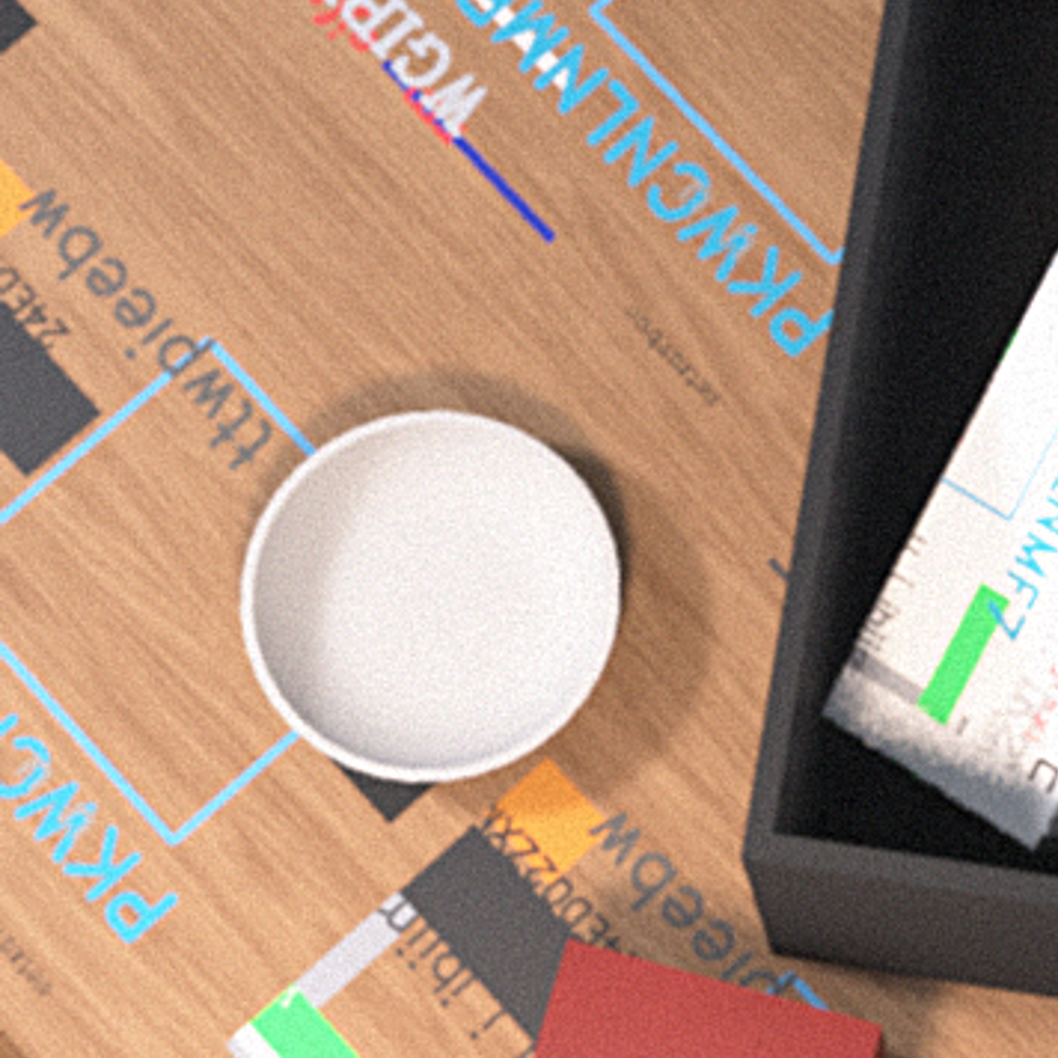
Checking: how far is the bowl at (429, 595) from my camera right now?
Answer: The bowl at (429, 595) has a depth from the camera of 1.35 metres.
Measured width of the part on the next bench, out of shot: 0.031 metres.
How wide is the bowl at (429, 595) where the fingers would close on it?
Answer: Measured across, the bowl at (429, 595) comes to 0.11 metres.
